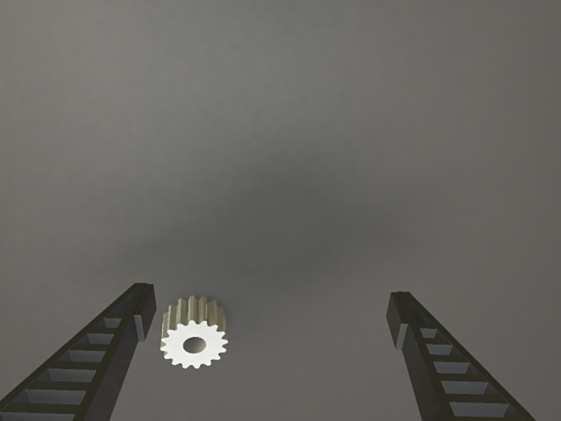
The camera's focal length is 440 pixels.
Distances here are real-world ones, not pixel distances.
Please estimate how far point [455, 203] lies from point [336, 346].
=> Around 8.9 centimetres
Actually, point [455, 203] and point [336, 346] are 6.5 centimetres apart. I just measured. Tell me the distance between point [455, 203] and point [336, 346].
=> 6.5 centimetres
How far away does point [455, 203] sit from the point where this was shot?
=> Around 13.5 centimetres
